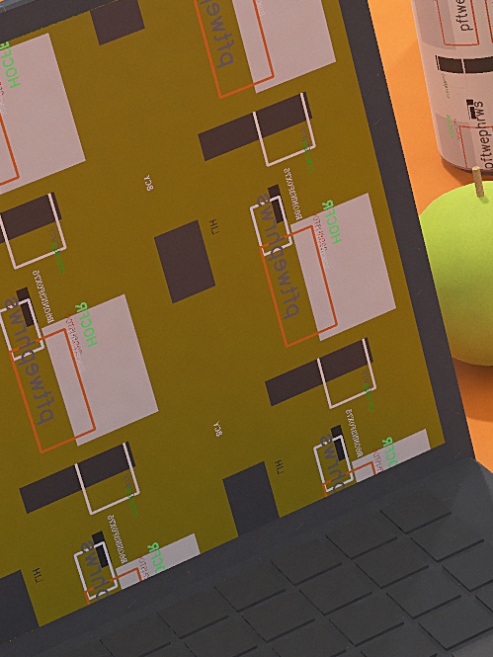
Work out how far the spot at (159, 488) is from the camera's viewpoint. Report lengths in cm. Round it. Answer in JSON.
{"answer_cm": 76}
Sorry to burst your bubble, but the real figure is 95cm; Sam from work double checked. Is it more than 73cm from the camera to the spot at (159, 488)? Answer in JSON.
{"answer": true}
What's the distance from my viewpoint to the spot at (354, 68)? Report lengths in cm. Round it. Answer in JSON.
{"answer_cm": 93}
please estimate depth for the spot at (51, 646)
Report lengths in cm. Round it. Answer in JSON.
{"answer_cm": 95}
